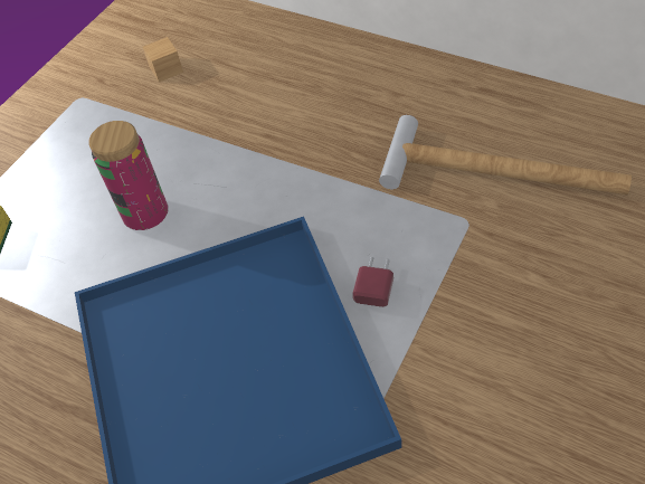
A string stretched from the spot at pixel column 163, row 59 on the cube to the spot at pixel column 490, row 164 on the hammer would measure 50.4 cm.
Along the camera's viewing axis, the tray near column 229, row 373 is 86.8 cm out.
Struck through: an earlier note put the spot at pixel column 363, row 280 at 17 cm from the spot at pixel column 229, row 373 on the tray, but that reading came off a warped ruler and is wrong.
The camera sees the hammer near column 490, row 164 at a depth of 98.9 cm.
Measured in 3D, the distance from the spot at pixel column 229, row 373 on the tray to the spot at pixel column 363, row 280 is 18.3 cm.
